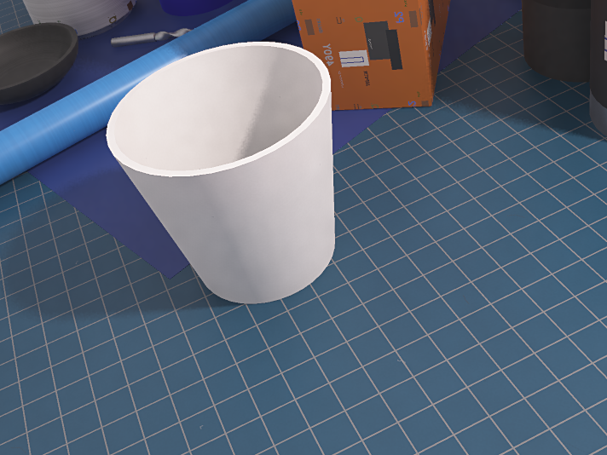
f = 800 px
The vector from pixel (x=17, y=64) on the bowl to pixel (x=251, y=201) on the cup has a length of 12.4 in.
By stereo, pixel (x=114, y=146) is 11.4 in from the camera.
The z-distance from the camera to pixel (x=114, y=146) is 11.4 in.
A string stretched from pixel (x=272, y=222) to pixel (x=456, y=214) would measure 3.6 in.
